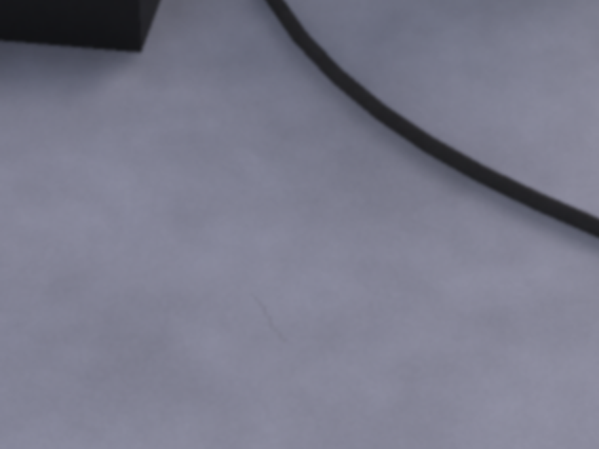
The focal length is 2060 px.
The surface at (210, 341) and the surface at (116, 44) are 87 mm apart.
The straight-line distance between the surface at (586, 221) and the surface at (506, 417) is 49 mm.
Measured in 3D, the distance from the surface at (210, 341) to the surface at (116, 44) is 87 mm.
